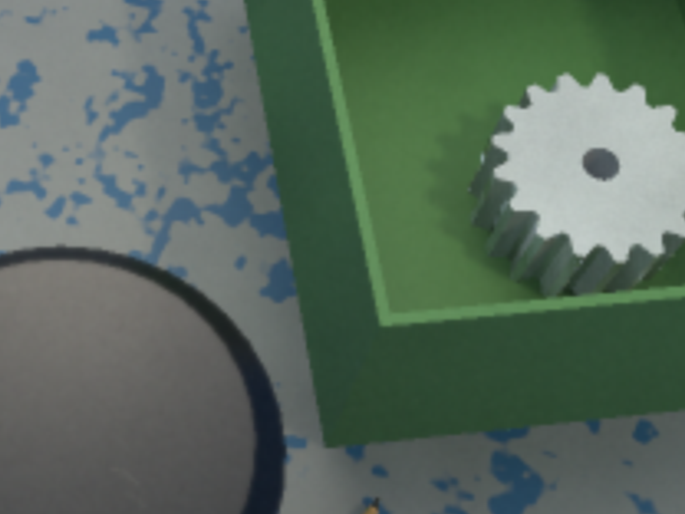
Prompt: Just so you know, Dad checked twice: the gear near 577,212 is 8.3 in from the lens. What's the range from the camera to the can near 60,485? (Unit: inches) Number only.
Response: 3.8

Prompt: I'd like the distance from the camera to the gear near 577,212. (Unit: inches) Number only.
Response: 8.3

